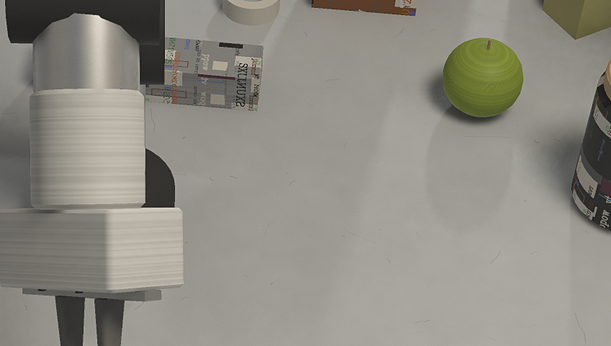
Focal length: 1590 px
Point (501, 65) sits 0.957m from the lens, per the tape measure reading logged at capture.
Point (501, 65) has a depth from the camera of 0.957m.
